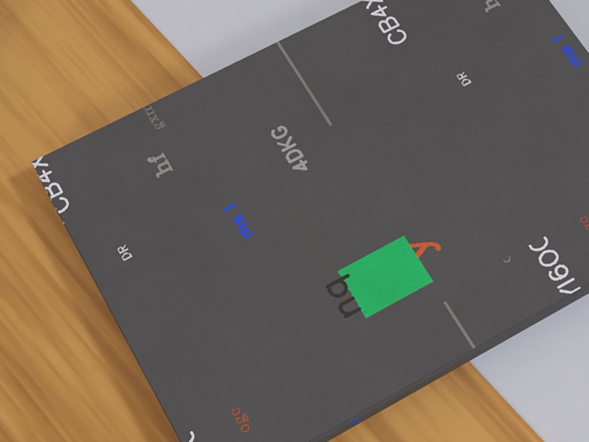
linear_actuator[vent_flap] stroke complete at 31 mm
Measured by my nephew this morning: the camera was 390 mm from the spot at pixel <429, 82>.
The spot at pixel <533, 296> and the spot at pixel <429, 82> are 77 mm apart.
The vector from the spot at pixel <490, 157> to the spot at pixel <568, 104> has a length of 32 mm.
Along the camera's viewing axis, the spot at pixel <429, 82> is 390 mm out.
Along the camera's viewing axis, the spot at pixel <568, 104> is 388 mm out.
